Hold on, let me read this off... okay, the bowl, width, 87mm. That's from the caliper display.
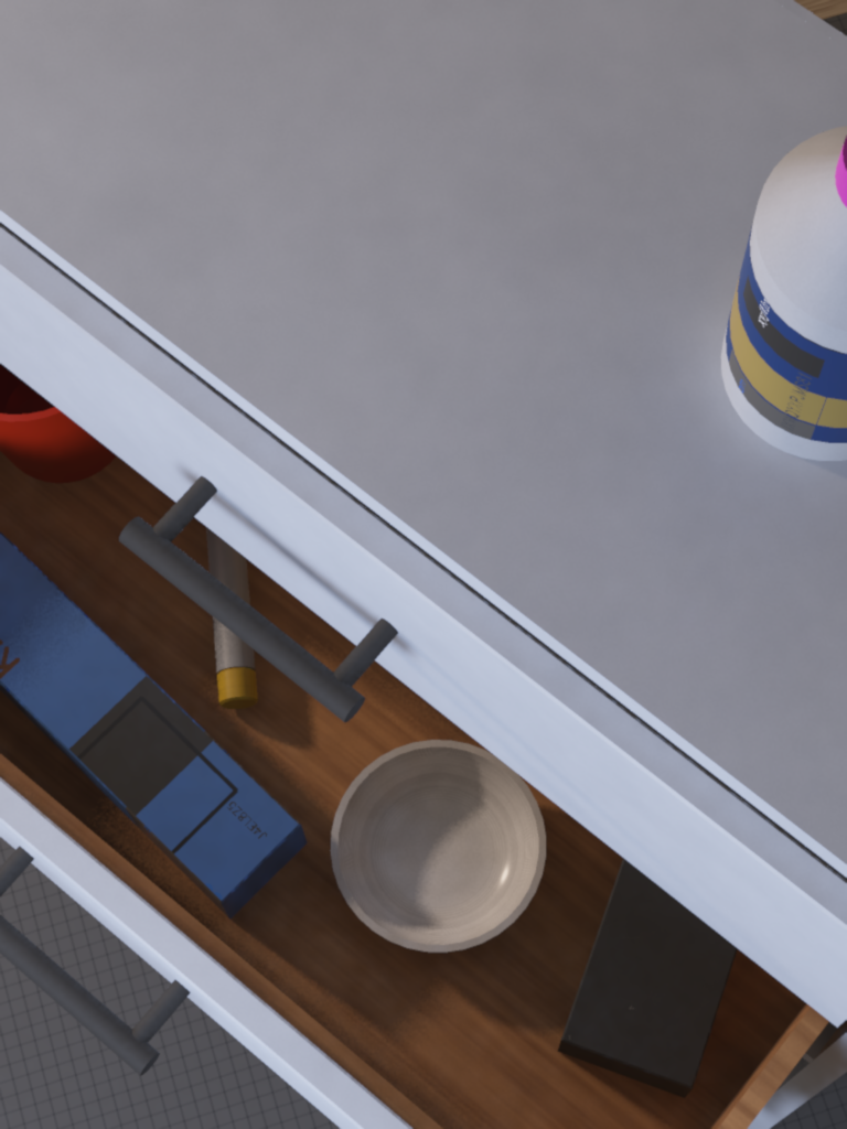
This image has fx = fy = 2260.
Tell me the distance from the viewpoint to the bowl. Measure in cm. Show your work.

Real size = 8.7 cm (as stated)
Edges: (331, 846), (545, 846)
Apparent size = 545 - 331 = 214 px
Depth = focal length * real size / apparent size = 2260 * 8.7 / 214 = 91.9 cm
